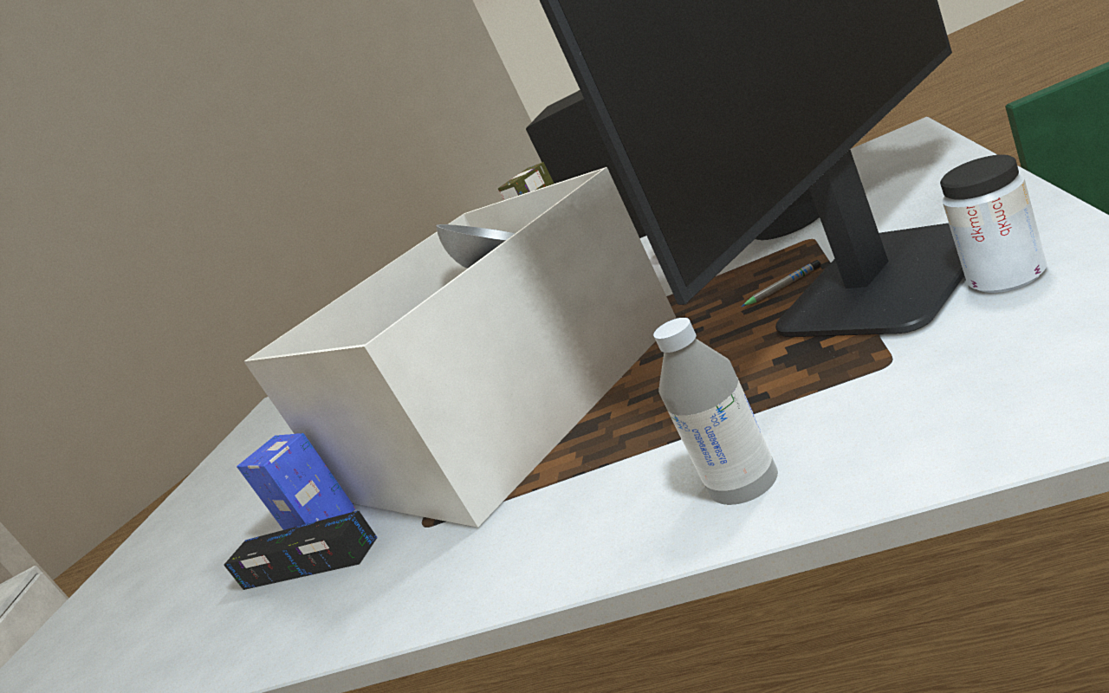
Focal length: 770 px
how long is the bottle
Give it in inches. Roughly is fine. 6 inches
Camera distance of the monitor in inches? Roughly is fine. 27 inches
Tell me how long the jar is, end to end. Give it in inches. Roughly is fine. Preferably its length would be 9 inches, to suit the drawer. 5 inches
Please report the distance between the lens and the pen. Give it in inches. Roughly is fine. 37 inches
